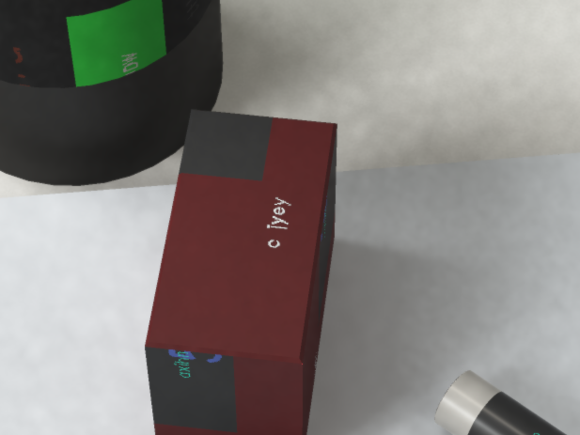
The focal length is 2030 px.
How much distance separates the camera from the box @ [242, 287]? 43 cm
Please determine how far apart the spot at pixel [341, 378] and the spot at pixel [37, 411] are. 7 cm
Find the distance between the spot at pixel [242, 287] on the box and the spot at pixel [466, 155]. 11 cm
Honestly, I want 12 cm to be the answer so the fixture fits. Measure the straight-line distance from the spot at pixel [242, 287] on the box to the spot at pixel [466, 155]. 11 cm
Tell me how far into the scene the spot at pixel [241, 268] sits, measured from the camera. 43 cm
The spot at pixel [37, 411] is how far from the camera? 47 cm
